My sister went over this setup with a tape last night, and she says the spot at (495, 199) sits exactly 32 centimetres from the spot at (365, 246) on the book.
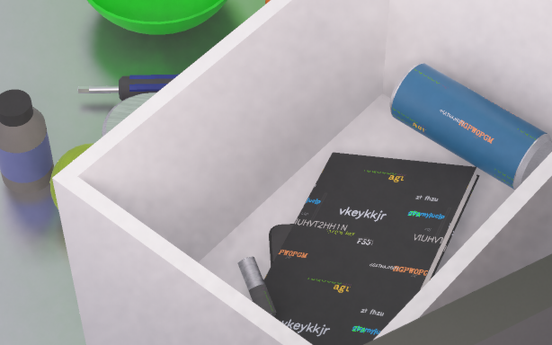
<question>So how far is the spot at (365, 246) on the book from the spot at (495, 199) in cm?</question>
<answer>32 centimetres</answer>
